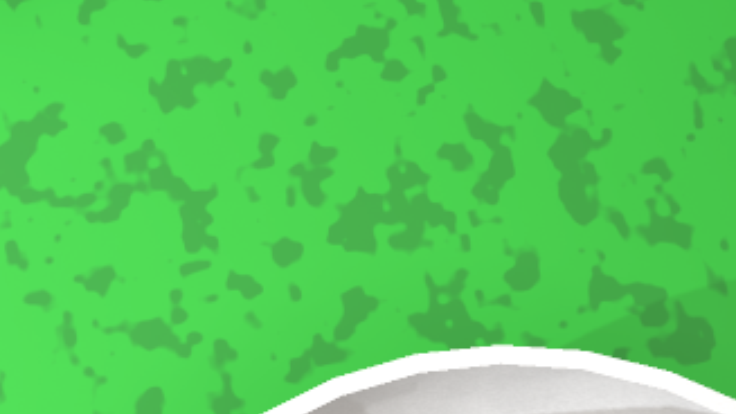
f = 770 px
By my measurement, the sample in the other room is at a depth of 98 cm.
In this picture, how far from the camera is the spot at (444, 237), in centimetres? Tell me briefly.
The spot at (444, 237) has a depth from the camera of 17.5 centimeters.
